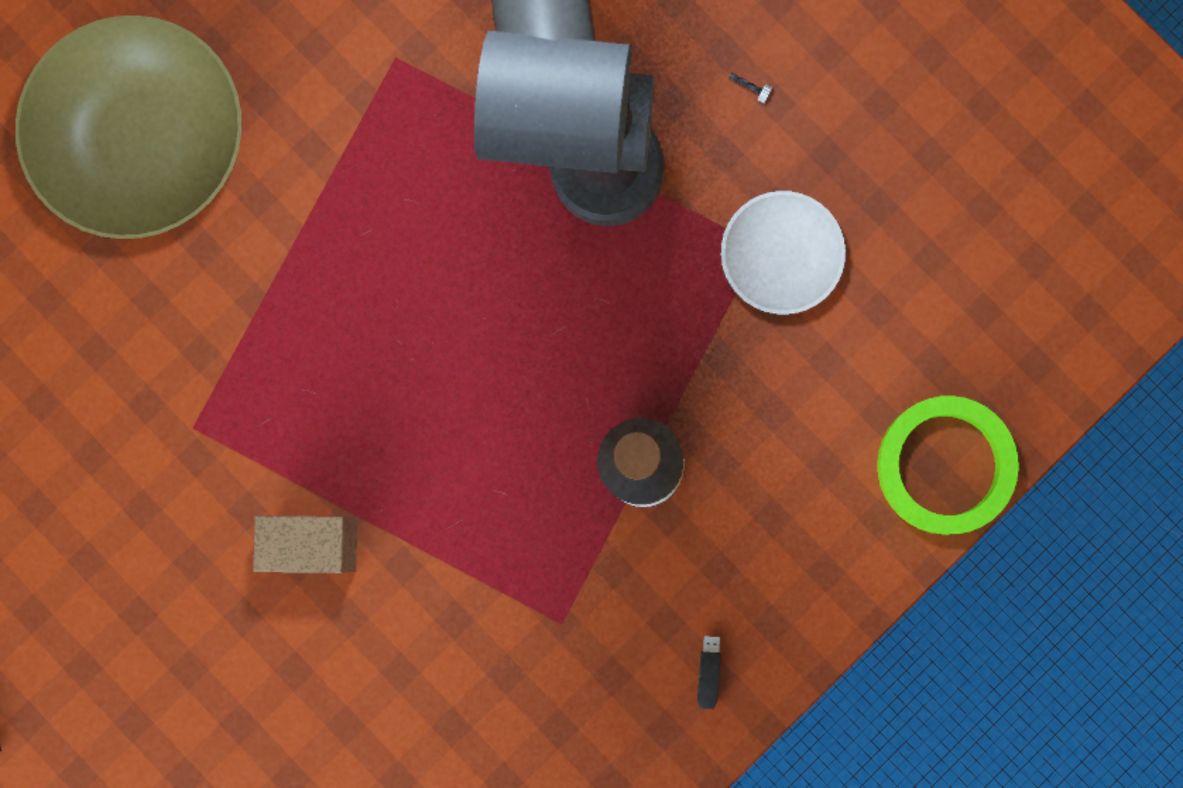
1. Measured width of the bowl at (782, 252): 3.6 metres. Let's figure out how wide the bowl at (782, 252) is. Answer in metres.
Roughly 0.09 metres. The 3.6 metres figure must have the wrong number or unit.
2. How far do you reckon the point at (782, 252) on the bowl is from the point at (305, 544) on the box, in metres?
Approximately 0.42 metres.
